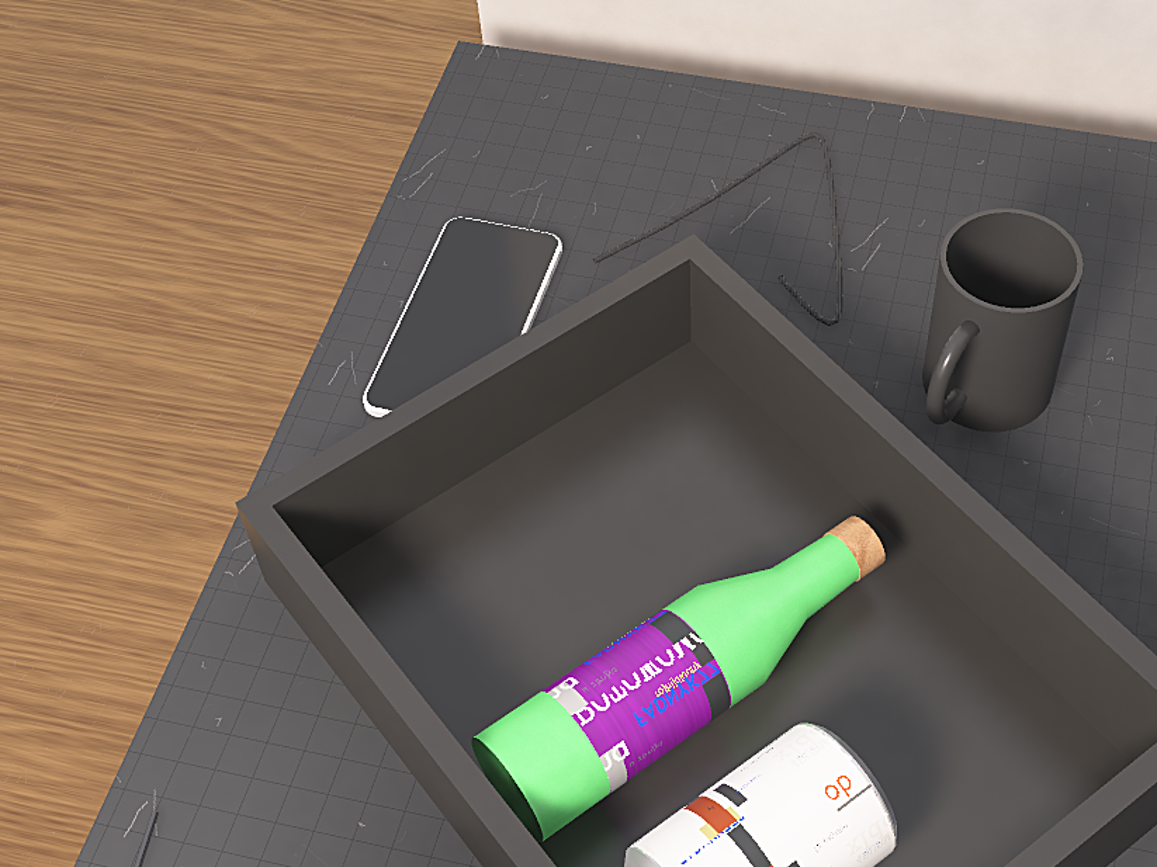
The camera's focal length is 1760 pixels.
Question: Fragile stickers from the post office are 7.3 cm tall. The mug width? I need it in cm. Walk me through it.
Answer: Distance ≈ 96.2 cm
Edges: (932, 309), (1067, 331)
Apparent span = √((1067 - 932)² + (331 - 309)²) = 137 px
Real span = distance · apparent span / focal length = 96.2 · 137 / 1760 = 7.5 cm
